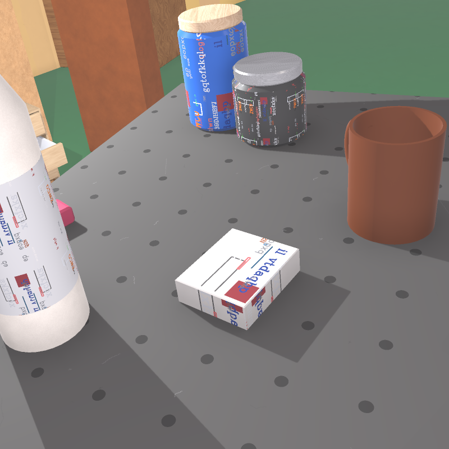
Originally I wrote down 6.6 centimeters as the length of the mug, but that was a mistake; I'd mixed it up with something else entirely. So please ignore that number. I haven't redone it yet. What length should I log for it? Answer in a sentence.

The longest visible dimension of the mug is 12.6 centimeters.

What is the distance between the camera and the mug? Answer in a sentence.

In camera coordinates, the mug has a depth of 47 centimeters.

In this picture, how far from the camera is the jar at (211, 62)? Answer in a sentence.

The range from the camera to the jar at (211, 62) is 70.2 centimeters.

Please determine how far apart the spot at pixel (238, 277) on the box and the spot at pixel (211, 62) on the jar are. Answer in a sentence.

The direct distance between the spot at pixel (238, 277) on the box and the spot at pixel (211, 62) on the jar works out to 34.3 centimeters.

